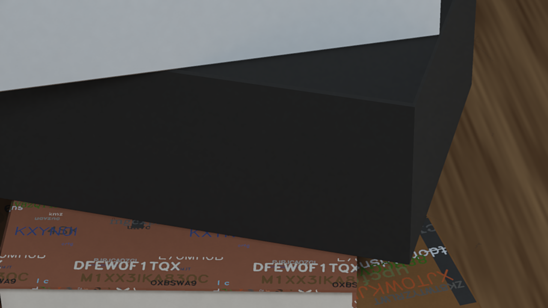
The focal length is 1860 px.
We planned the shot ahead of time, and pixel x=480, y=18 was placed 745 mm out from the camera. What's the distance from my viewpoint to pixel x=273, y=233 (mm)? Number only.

583

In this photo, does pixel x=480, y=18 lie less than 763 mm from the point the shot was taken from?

Yes.

